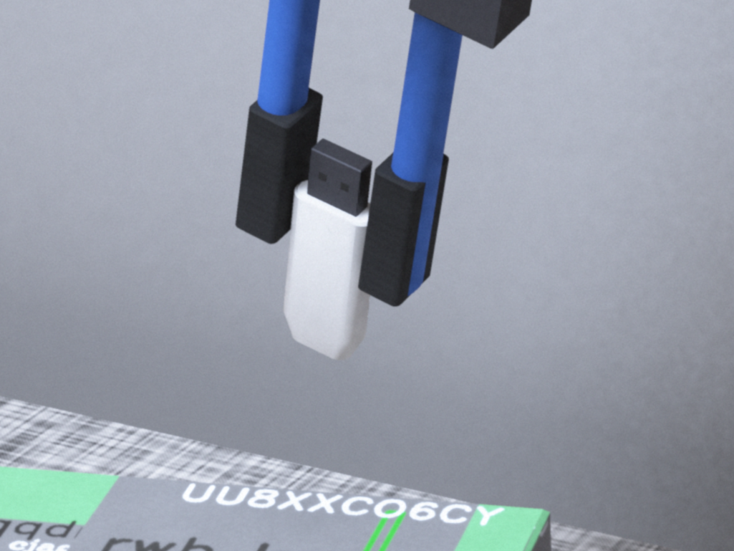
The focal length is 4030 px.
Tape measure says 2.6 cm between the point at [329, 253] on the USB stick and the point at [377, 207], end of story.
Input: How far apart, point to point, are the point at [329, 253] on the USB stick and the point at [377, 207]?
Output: 2.6 cm.
